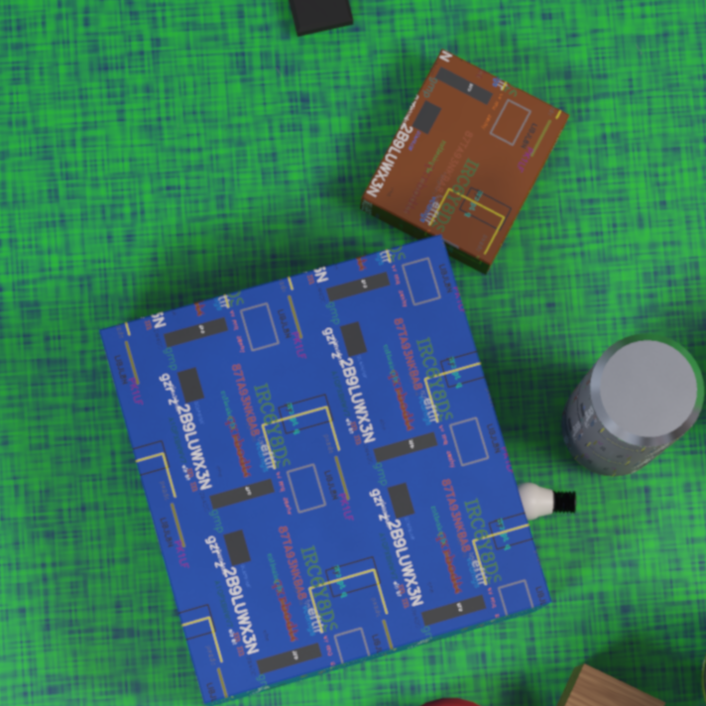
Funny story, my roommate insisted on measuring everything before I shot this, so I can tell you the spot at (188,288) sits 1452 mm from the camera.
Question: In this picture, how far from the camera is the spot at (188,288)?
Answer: 1452 mm.

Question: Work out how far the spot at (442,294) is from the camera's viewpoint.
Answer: Roughly 1359 mm.

